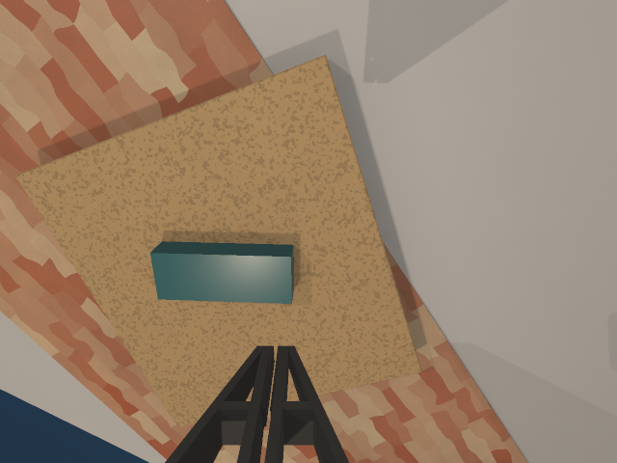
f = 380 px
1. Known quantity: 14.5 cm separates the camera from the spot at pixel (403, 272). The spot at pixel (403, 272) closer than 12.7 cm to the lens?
No
